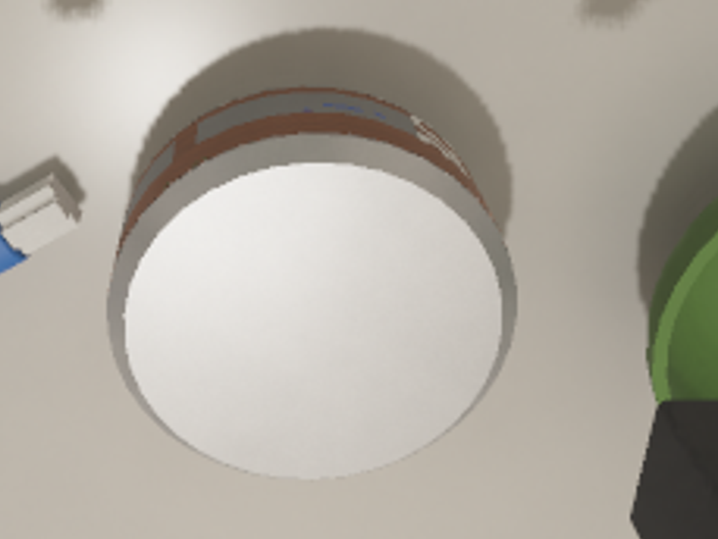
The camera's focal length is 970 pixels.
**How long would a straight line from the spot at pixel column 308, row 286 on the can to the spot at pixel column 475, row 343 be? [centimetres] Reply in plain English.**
Going straight from the spot at pixel column 308, row 286 on the can to the spot at pixel column 475, row 343 covers 3.7 cm.

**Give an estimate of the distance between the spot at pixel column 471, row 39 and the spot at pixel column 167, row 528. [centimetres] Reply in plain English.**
From the spot at pixel column 471, row 39 to the spot at pixel column 167, row 528 it is 15.6 cm.

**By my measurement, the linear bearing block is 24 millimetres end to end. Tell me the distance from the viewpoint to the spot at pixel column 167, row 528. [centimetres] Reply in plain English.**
The spot at pixel column 167, row 528 is at a depth of 27.1 cm.

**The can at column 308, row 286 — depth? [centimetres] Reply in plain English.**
Measured from the camera, the can at column 308, row 286 is 19.5 cm away.

